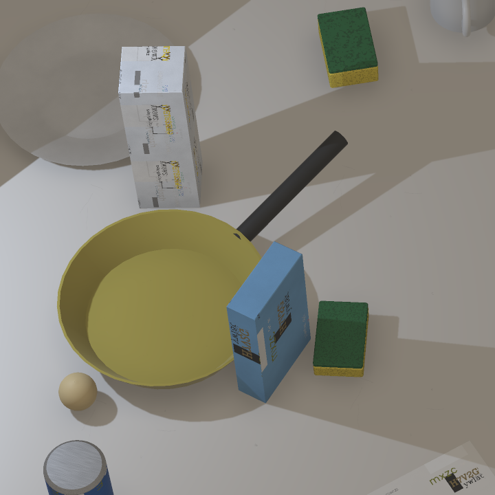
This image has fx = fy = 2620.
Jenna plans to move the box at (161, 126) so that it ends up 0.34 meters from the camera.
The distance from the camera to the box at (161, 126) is 2.95 meters.
